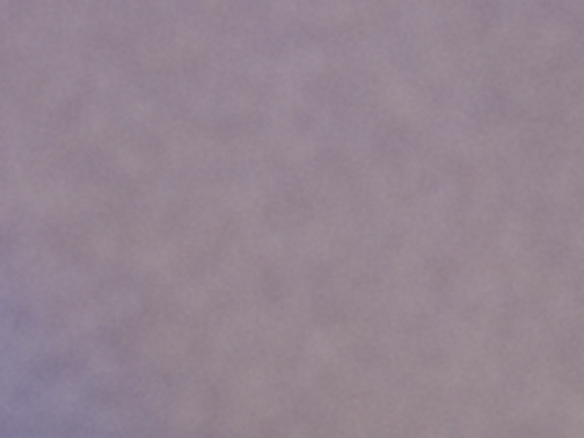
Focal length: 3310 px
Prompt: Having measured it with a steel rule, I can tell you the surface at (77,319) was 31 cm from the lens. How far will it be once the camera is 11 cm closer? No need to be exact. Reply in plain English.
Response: That would be 20 cm.

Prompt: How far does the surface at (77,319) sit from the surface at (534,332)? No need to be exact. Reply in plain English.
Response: I get 8 cm.

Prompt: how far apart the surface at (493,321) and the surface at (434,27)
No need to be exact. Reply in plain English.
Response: It comes to 3 cm.

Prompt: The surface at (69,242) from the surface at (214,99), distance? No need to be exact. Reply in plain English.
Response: It comes to 4 cm.

